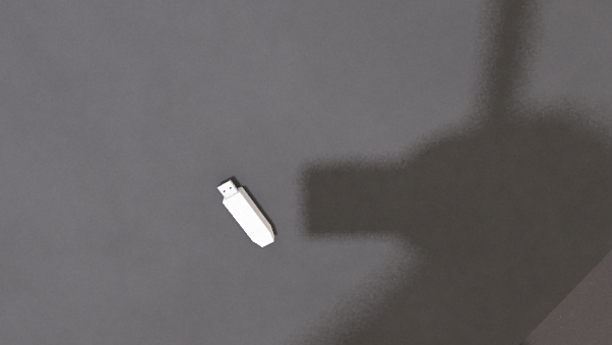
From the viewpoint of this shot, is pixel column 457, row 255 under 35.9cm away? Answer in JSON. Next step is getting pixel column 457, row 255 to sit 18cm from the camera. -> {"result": true}
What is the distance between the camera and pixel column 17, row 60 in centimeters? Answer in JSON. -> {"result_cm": 17.9}
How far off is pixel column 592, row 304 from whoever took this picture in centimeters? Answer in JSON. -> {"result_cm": 129.1}
